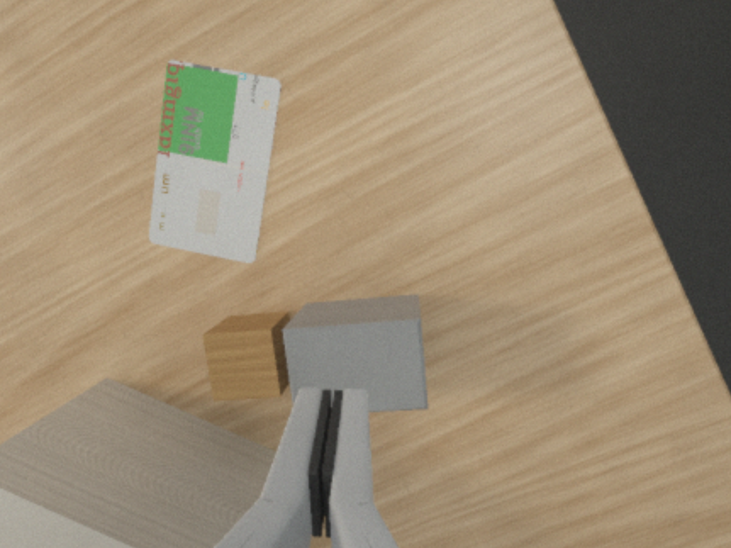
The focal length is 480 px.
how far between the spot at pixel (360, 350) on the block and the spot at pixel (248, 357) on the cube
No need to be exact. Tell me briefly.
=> Estimated: 5 cm.
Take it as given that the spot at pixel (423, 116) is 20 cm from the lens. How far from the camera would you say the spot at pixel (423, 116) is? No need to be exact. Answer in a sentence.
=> That's given as 20 cm.
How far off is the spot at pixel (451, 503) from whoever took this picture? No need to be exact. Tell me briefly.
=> Depth: 23 cm.
